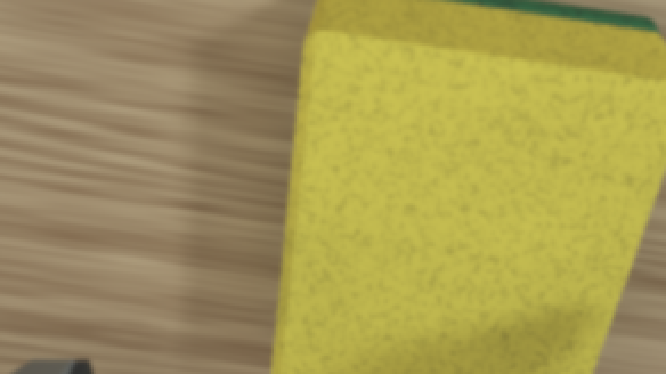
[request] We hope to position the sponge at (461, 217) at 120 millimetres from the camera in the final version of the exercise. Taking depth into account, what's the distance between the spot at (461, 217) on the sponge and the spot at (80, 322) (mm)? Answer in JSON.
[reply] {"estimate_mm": 107}
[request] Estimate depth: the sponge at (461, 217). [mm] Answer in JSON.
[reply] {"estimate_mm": 153}
